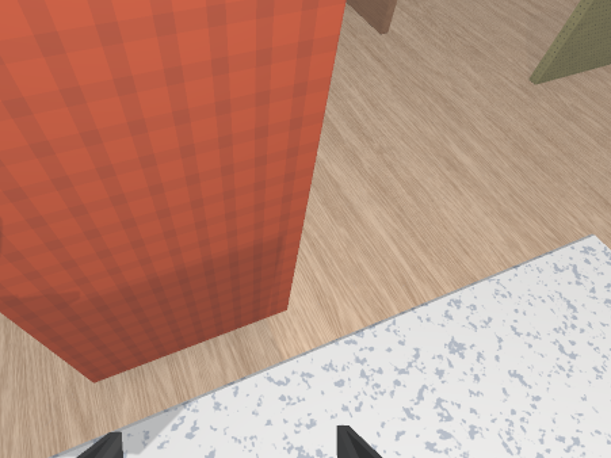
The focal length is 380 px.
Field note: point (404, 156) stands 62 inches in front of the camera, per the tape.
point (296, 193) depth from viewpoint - 27 inches.
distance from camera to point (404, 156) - 62 inches.
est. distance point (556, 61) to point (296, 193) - 70 inches.
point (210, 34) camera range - 16 inches.
